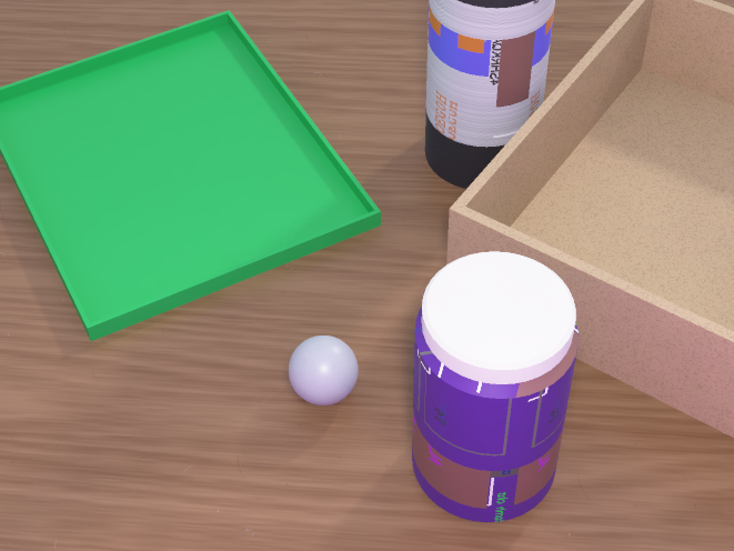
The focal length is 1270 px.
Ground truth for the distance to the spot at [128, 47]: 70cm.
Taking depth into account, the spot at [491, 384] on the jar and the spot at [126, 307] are 21.1cm apart.
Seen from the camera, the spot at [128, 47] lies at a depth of 70cm.
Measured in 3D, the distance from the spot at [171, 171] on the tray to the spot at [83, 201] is 4.7cm.
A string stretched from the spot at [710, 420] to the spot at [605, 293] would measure 7.2cm.
